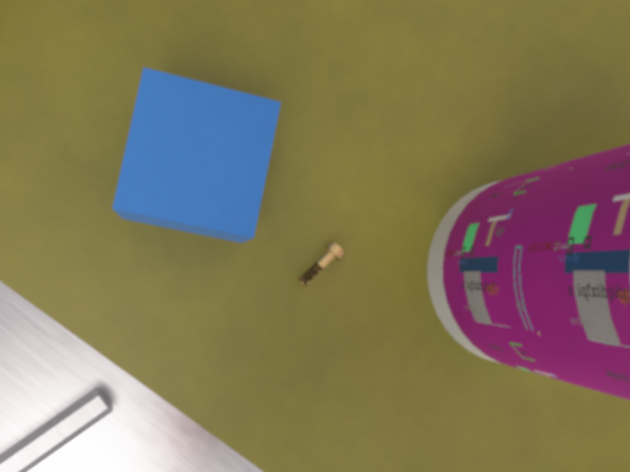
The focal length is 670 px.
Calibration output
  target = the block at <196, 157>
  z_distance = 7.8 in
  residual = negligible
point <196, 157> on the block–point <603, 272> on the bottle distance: 4.5 in
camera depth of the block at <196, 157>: 7.8 in
